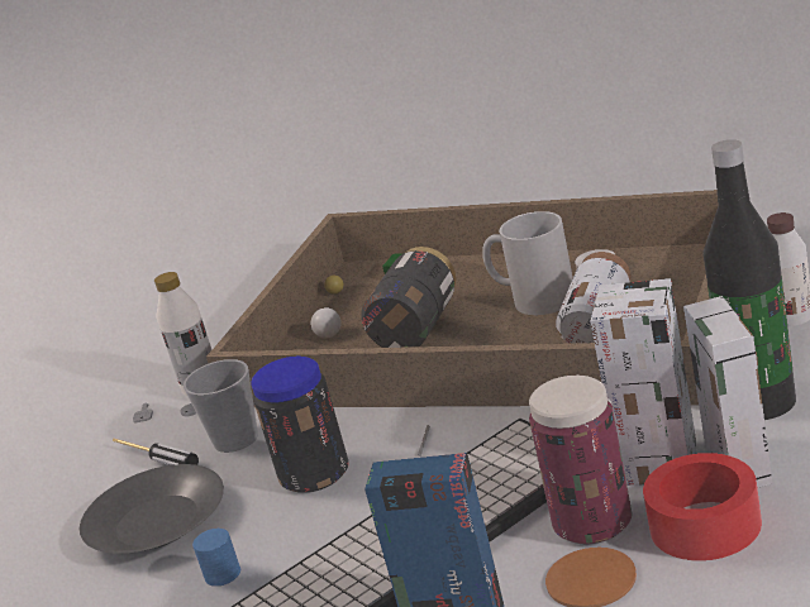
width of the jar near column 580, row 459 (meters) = 0.08
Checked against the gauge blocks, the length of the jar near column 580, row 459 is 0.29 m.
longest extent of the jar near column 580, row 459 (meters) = 0.29
